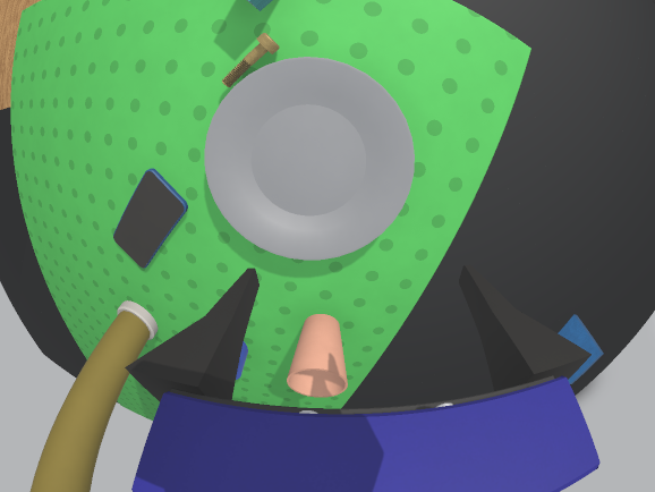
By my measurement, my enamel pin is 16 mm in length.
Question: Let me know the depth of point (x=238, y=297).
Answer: Point (x=238, y=297) sits 105 mm from the camera.

